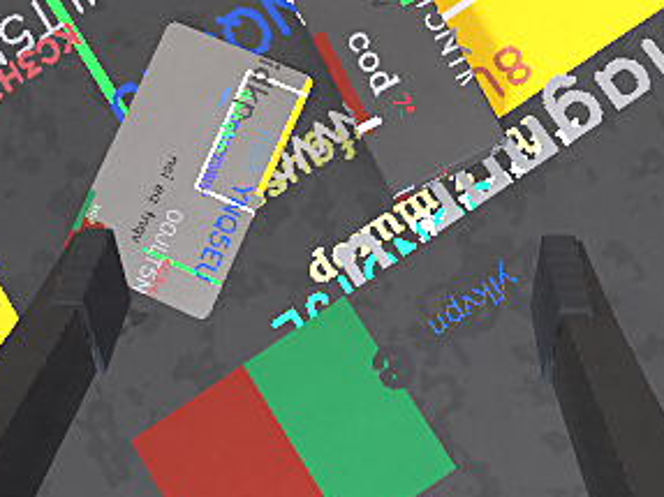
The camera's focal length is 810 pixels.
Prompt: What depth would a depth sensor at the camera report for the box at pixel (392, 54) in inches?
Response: 9.4 inches

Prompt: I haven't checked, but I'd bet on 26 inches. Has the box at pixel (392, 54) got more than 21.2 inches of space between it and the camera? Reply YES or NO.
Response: NO

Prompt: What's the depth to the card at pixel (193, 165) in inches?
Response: 10.5 inches

